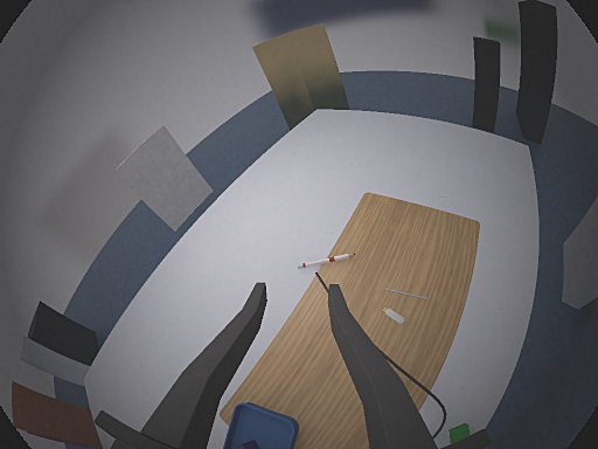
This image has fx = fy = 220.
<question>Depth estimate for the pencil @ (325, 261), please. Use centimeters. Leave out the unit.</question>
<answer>43.7</answer>
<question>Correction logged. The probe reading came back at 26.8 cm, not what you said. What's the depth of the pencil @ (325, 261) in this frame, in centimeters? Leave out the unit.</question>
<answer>26.8</answer>
